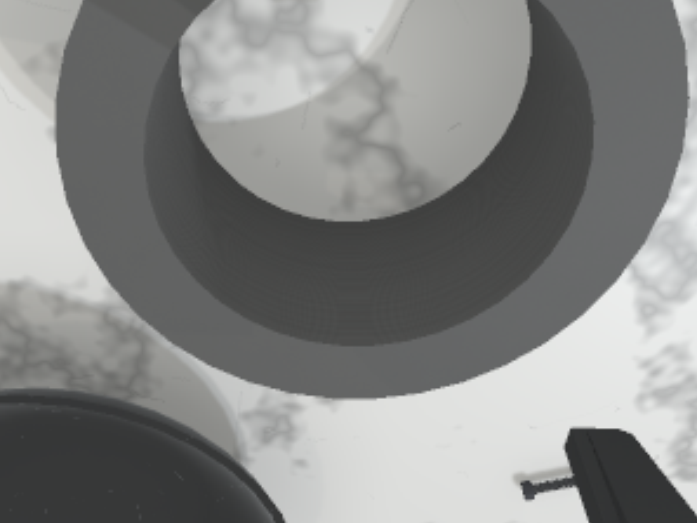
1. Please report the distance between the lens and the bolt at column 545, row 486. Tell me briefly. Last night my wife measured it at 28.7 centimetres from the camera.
No need to estimate: it's 28.7 centimetres.
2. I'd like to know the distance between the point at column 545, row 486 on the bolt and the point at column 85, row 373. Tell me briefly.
It comes to 16.5 centimetres.
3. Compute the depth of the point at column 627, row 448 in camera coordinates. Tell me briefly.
The depth is 14.3 centimetres.
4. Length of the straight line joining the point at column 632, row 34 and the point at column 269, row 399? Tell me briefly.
Straight line: 16.4 centimetres.
